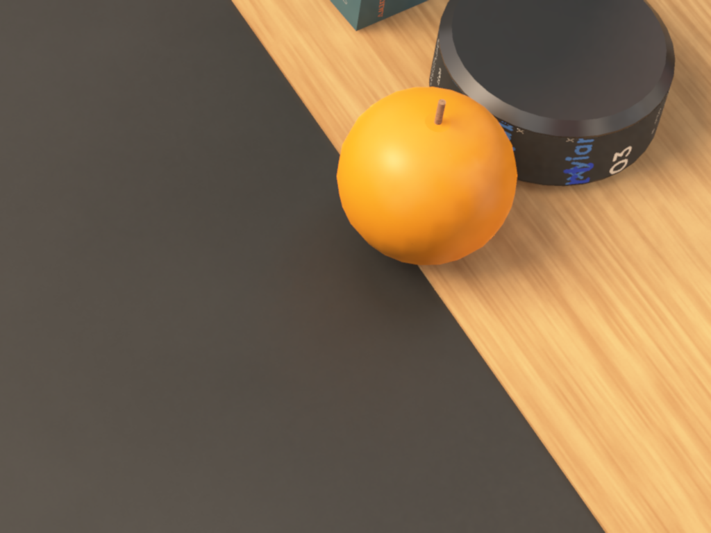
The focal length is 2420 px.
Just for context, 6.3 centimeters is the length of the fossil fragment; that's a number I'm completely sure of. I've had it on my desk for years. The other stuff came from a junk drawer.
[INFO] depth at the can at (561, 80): 84.5 centimeters
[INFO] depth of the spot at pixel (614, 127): 83.8 centimeters
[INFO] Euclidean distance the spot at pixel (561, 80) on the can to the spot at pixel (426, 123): 7 centimeters
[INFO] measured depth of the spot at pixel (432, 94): 80.9 centimeters
